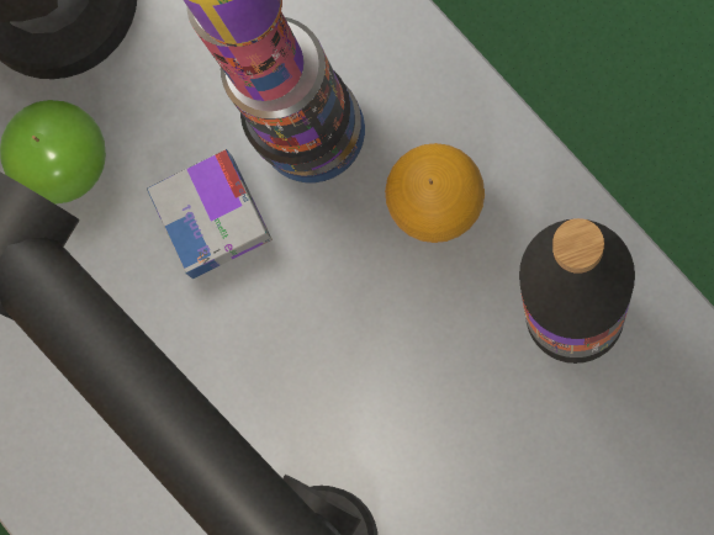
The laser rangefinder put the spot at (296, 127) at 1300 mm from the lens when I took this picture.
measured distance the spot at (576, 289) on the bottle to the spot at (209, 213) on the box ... 409 mm
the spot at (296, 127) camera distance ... 1300 mm
